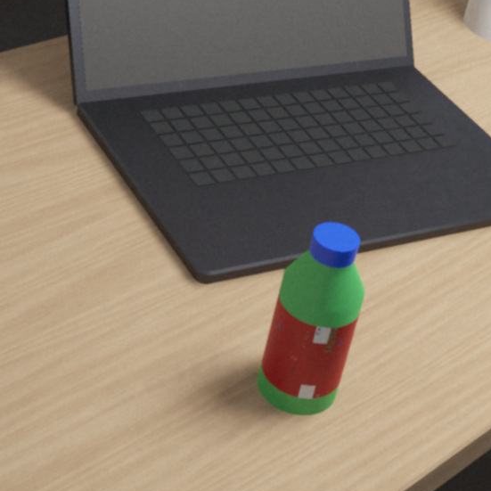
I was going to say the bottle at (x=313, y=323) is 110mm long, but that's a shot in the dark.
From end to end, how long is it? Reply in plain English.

The overall length of the bottle at (x=313, y=323) works out to 133mm.

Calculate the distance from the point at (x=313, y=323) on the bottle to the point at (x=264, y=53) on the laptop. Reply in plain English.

The distance from the point at (x=313, y=323) on the bottle to the point at (x=264, y=53) on the laptop is 427mm.

